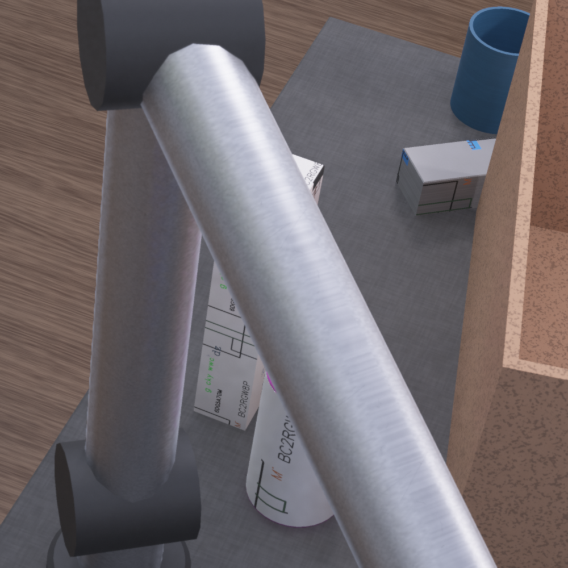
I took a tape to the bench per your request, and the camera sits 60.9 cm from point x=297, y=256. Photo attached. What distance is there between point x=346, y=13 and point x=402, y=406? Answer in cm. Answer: 166.1
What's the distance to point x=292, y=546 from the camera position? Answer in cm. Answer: 93
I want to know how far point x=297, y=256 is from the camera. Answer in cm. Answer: 60.9
